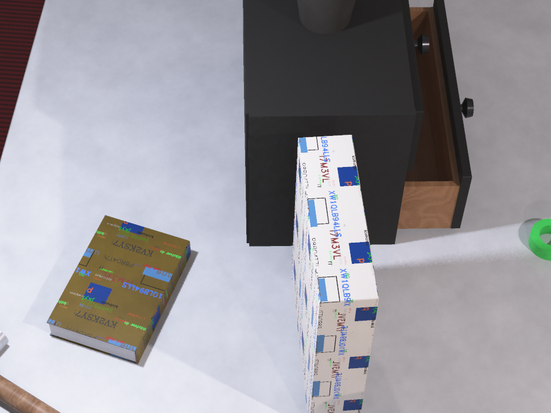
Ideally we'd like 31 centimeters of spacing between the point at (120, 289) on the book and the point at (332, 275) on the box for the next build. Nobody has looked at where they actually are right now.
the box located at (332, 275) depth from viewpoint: 122 centimeters.
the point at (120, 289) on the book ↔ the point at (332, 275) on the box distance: 37 centimeters.
